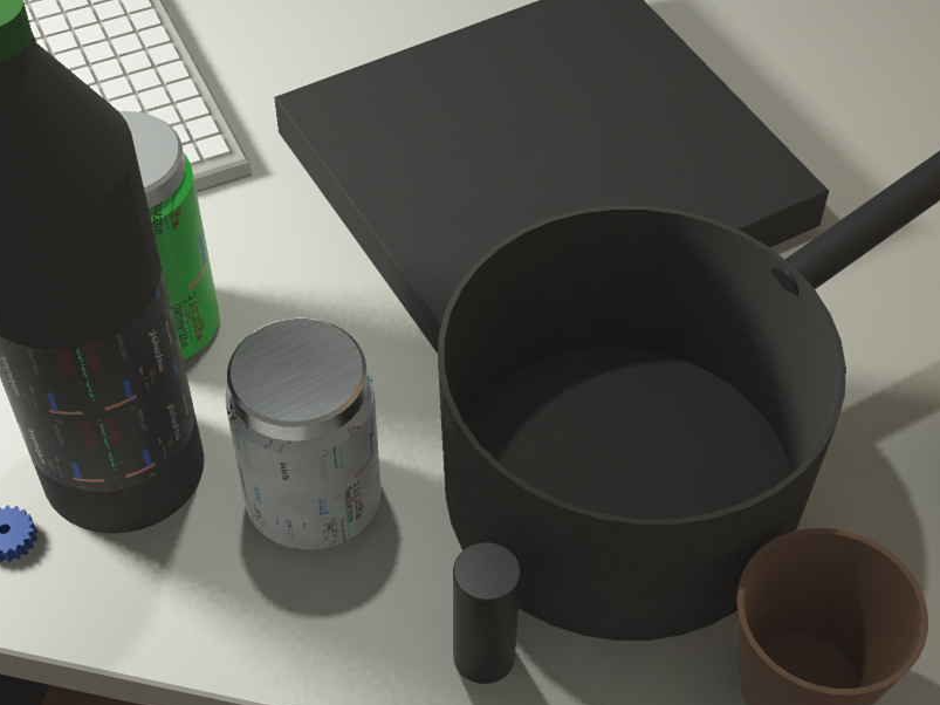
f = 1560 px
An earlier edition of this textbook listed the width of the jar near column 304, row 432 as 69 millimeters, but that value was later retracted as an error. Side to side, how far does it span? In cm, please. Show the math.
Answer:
Depth ≈ 76.4 cm
Endpoints: (233, 441), (376, 425)
Span in pixels = √((376 − 233)² + (441 − 425)²) = 144 px
Real span = depth × span in pixels / focal length = 76.4 × 144 / 1560 = 7.1 cm
